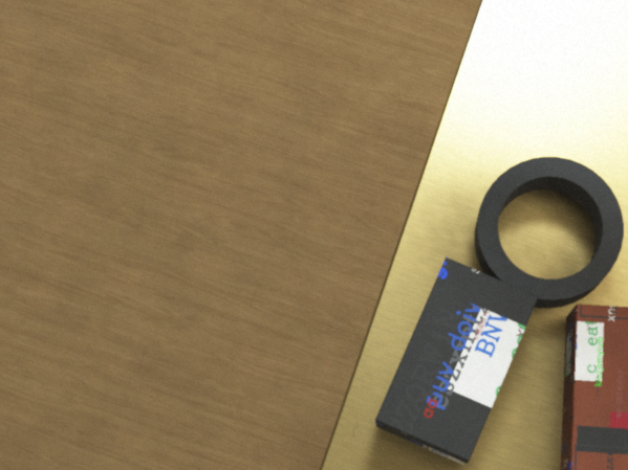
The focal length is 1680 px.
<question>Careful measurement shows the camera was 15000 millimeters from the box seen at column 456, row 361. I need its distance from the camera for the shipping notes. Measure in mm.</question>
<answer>About 1178 millimeters, going by the photo. Is 15000 millimeters a typo?</answer>
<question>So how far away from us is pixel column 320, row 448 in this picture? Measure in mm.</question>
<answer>2167 millimeters</answer>
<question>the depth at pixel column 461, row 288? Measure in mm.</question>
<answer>1187 millimeters</answer>
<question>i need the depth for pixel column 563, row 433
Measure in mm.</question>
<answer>1227 millimeters</answer>
